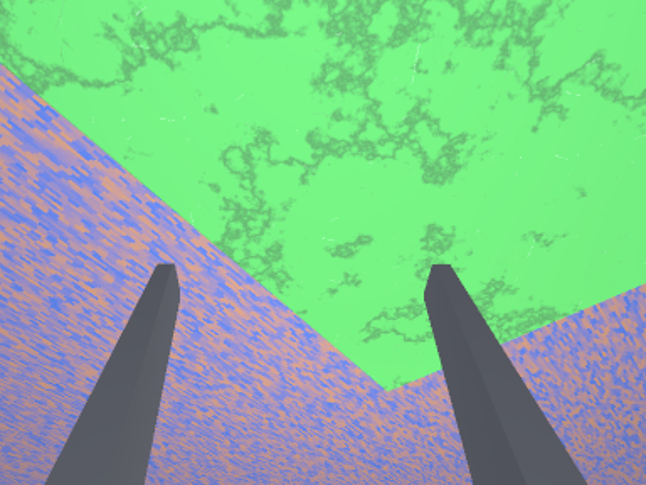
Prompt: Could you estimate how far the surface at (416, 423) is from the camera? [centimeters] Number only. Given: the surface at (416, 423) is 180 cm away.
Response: 180

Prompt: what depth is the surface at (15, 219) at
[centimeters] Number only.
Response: 106.4

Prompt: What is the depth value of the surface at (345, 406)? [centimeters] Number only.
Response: 169.6

